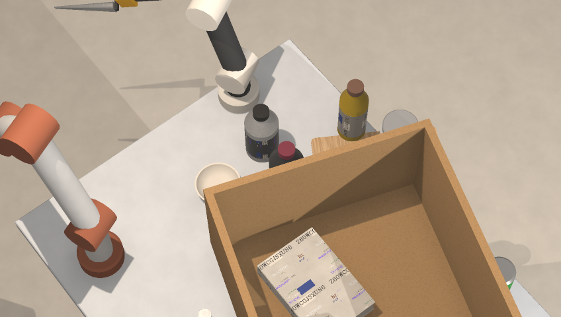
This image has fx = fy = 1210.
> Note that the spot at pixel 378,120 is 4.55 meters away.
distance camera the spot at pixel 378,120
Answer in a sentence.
The camera sees the spot at pixel 378,120 at a depth of 4.55 meters.
